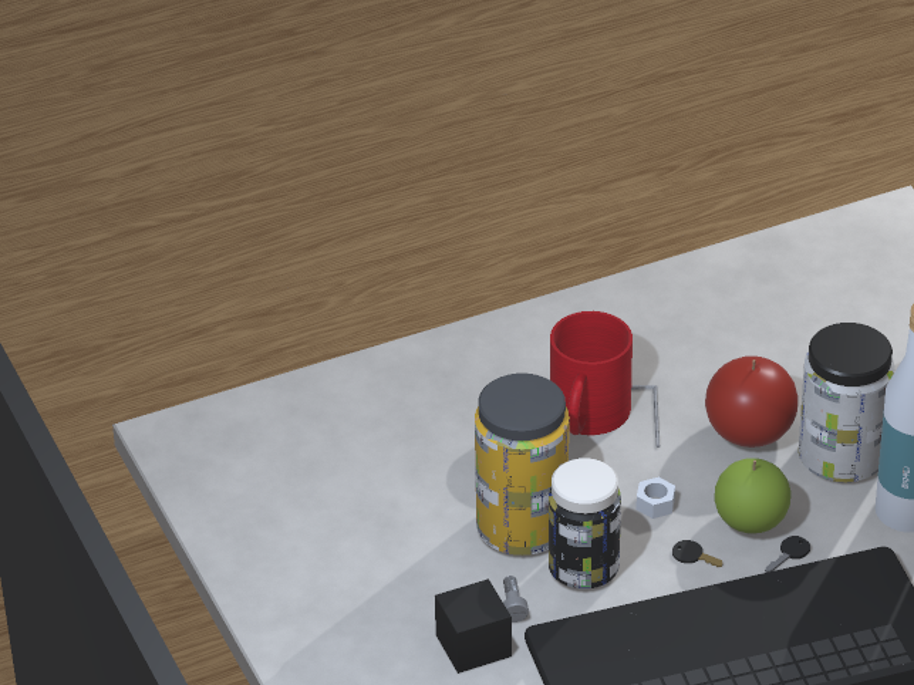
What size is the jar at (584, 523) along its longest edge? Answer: 0.12 metres.
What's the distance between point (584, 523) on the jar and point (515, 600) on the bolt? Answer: 0.09 metres.
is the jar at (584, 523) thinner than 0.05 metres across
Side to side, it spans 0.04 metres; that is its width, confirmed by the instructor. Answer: Yes.
